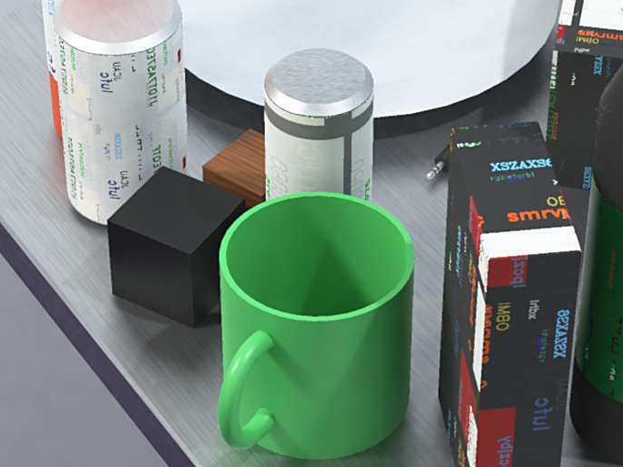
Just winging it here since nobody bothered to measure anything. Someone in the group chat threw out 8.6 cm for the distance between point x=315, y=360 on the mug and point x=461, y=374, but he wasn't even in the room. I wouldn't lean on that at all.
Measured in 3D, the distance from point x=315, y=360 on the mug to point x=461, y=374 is 6.7 cm.
